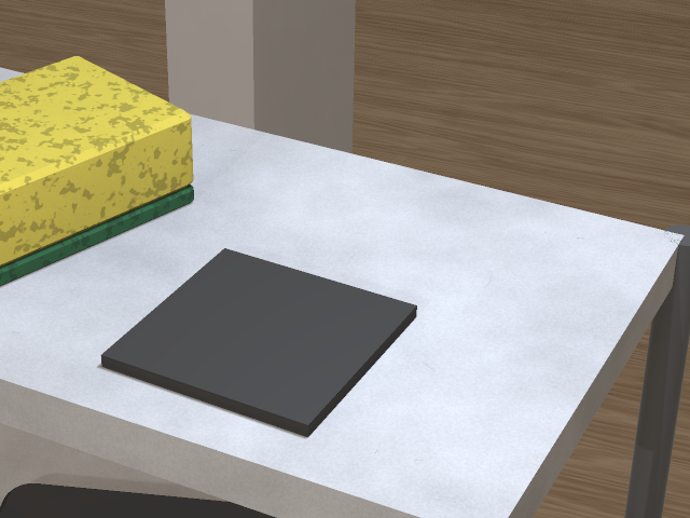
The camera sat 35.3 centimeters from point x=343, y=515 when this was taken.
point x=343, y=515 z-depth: 35.3 centimeters
